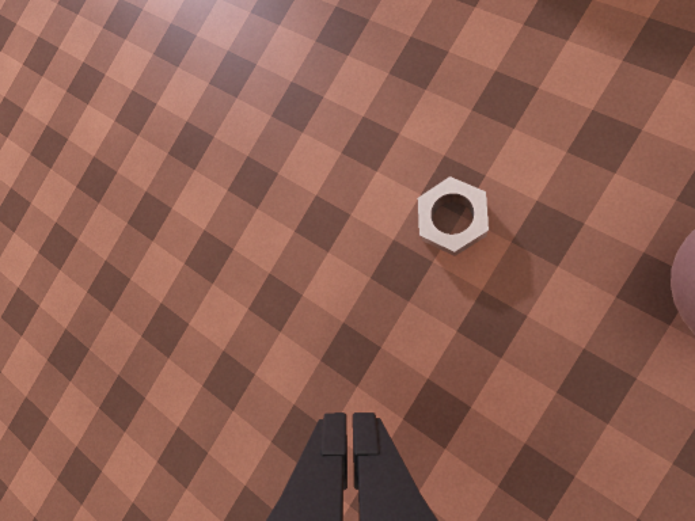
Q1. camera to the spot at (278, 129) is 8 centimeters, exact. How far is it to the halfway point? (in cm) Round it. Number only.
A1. 4

